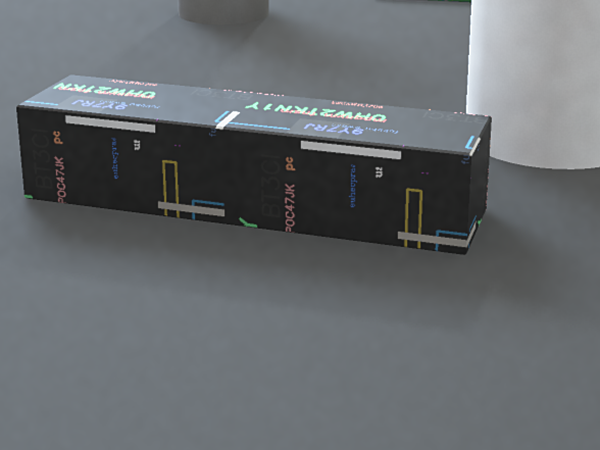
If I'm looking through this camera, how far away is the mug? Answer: 20.1 inches
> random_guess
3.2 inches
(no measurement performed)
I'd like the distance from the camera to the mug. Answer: 20.1 inches
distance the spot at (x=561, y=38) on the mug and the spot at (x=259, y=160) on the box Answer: 5.8 inches
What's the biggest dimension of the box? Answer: 7.4 inches
